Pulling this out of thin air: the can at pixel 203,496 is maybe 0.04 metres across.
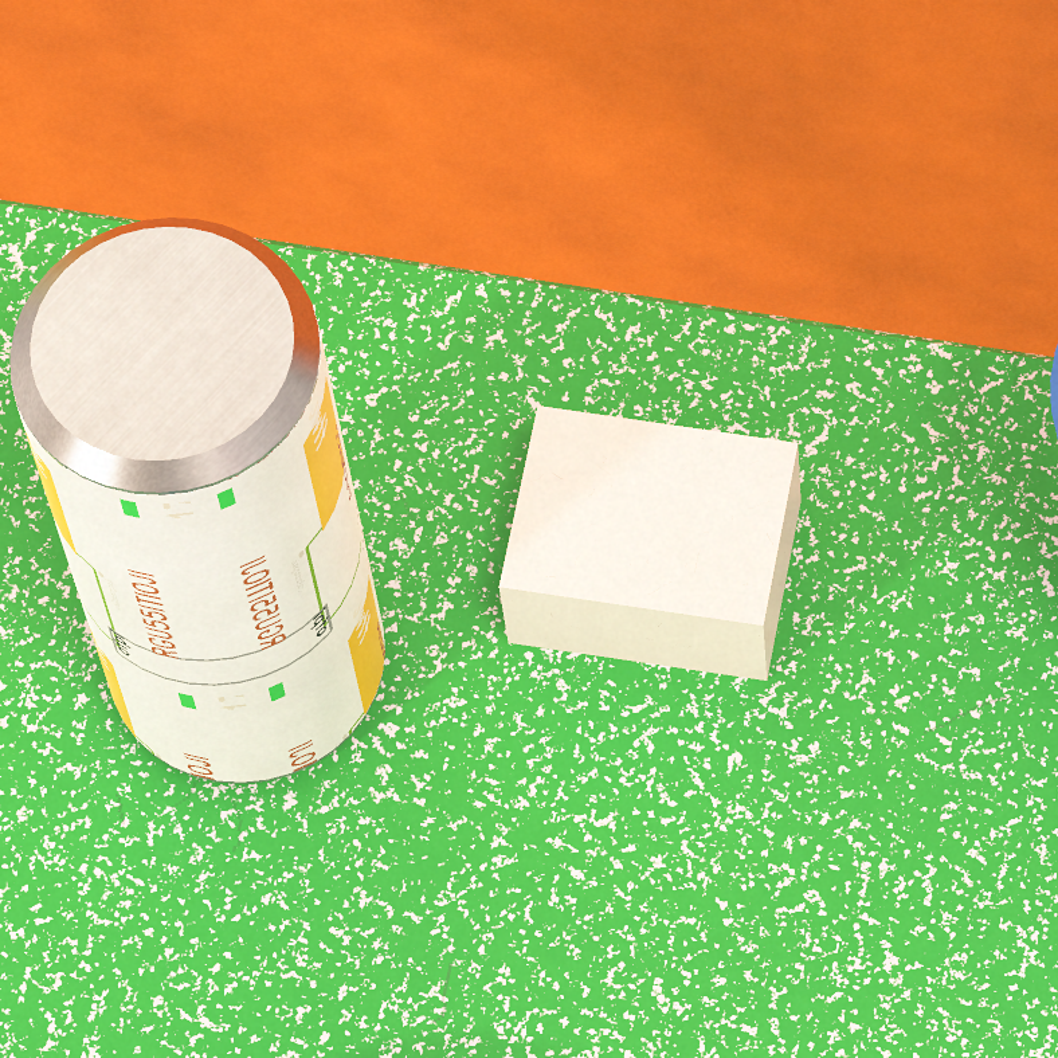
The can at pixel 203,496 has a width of 0.052 metres.
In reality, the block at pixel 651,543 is 0.053 metres wide.
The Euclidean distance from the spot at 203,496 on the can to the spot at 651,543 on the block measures 0.129 metres.
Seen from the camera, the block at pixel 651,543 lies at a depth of 1.049 metres.
